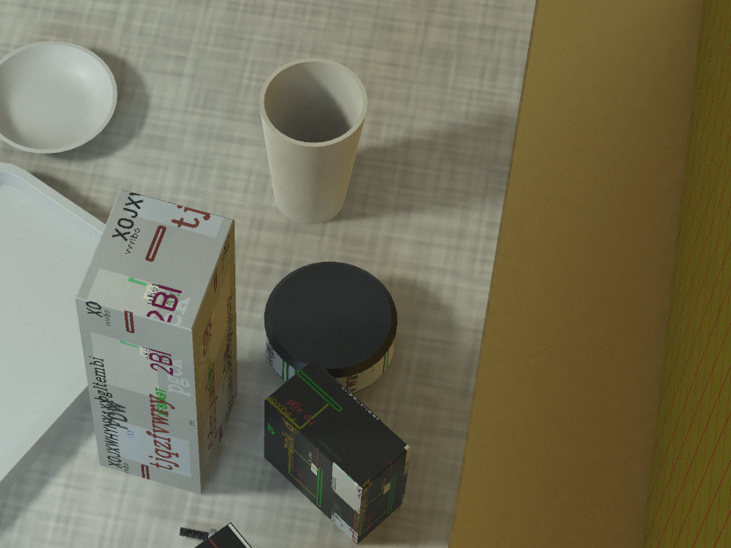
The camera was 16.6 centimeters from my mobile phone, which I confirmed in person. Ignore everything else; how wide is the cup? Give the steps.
Distance from the camera ~ 136.4 cm
Edge pixels: (266, 147), (360, 133)
Apparent size = sqrt((360 - 266)**2 + (147 - 133)**2) = 95 px
Focal length ~ 2160 px
Physical size = distance from the camera * apparent size / focal length = 136.4 * 95 / 2160 = 6.0 cm
